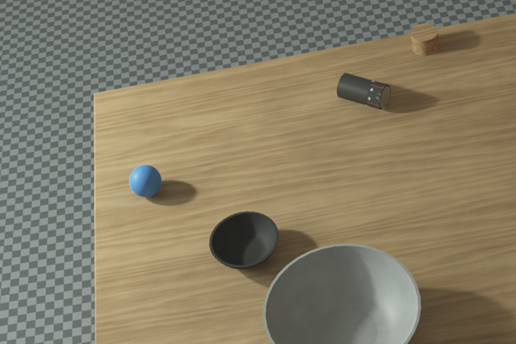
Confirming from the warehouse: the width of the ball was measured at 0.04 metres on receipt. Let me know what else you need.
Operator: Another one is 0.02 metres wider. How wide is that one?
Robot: 0.06 metres
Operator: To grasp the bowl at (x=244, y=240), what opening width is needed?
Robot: Around 0.08 metres
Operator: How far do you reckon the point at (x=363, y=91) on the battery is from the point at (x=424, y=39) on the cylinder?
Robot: Around 0.13 metres
